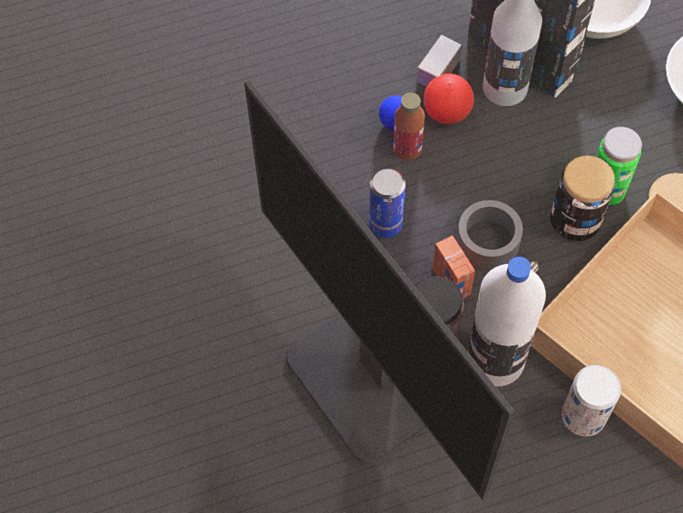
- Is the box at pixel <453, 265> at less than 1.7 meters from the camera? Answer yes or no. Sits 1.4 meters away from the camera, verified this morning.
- yes
